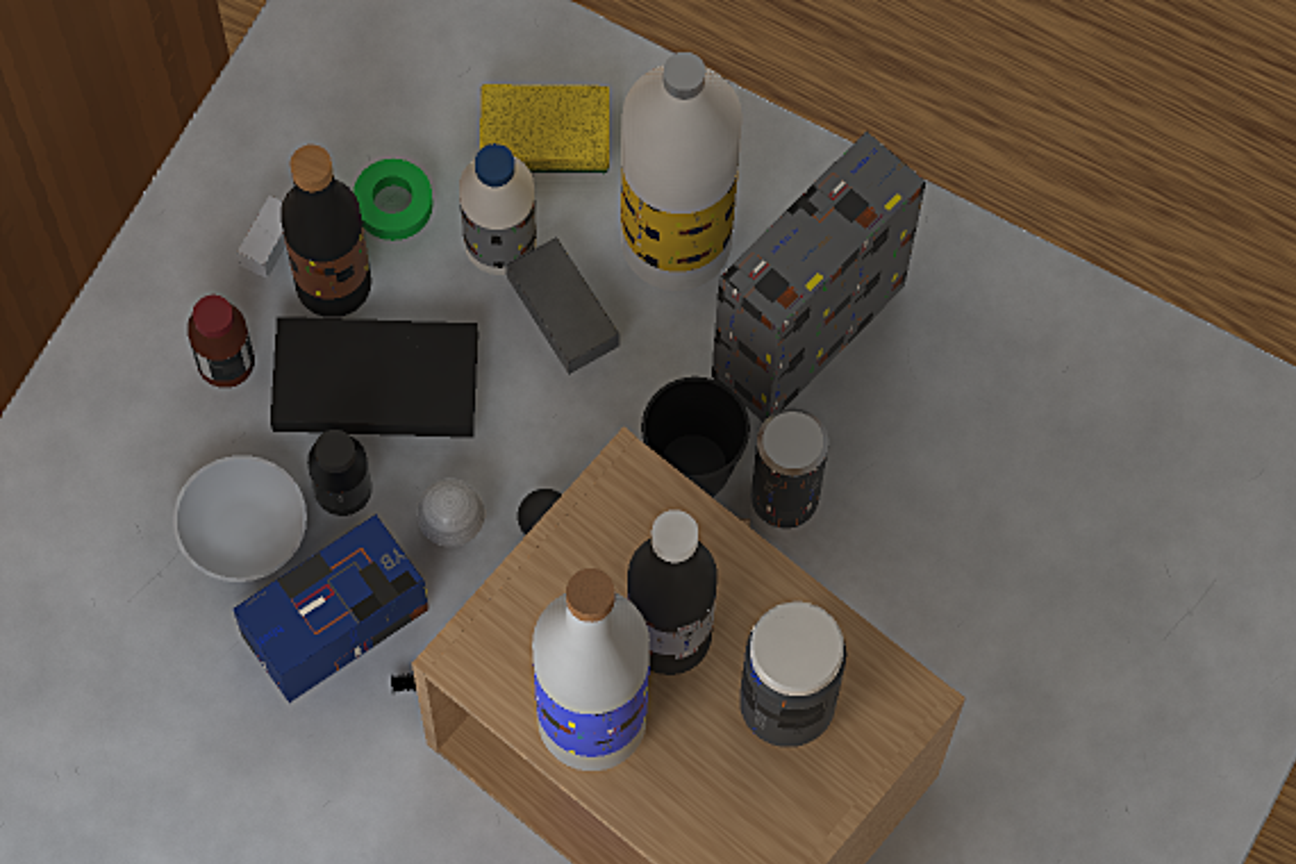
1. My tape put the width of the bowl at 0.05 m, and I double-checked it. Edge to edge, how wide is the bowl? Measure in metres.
0.05 m
